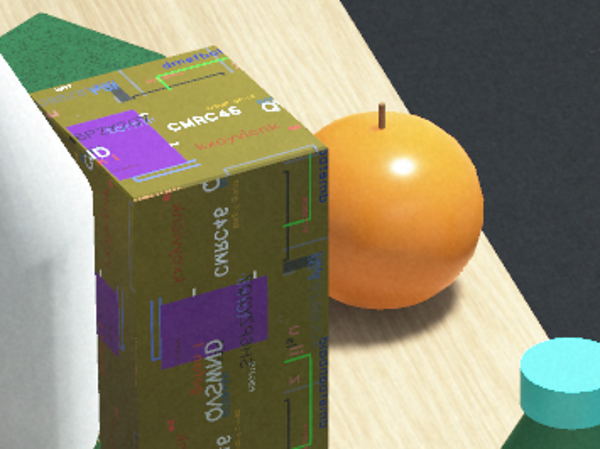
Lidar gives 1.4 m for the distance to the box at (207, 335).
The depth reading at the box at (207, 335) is 1.4 m.
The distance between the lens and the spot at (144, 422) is 1.4 m.
